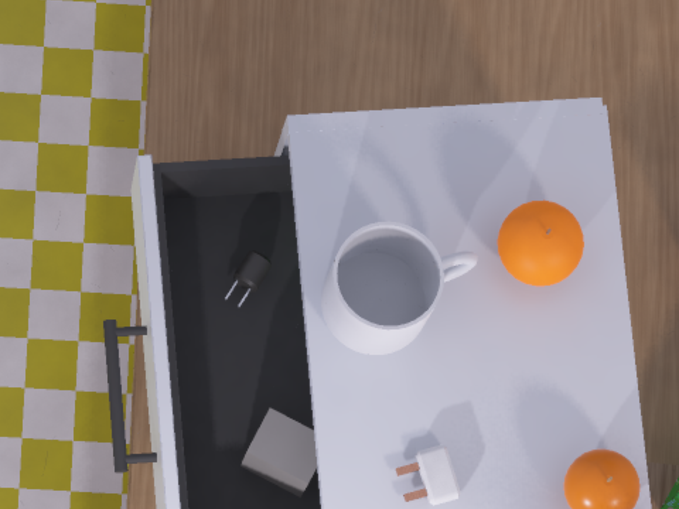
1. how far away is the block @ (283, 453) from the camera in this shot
Somewhere near 8.9 feet.
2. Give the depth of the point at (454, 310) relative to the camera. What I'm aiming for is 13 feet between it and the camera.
Somewhere near 8.8 feet.
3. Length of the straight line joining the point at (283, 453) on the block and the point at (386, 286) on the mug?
Just about 0.5 feet.
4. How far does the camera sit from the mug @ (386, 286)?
I'd estimate 8.8 feet.
